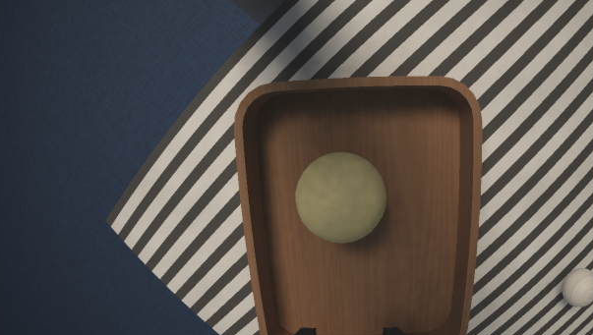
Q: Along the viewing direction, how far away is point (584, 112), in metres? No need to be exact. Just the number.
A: 0.24
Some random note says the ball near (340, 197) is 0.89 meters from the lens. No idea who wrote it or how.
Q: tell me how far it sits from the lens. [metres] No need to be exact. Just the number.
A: 0.22
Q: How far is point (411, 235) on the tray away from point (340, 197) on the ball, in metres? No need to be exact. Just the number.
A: 0.1
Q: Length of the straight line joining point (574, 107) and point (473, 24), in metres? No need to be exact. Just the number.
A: 0.12
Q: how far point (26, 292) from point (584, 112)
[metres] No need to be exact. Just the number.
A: 2.55
